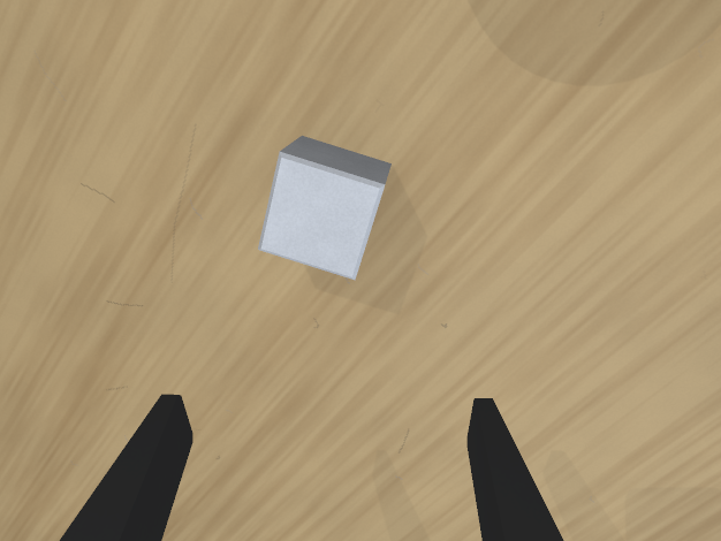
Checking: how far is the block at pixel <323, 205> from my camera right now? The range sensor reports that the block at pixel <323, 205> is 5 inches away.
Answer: 5 inches.
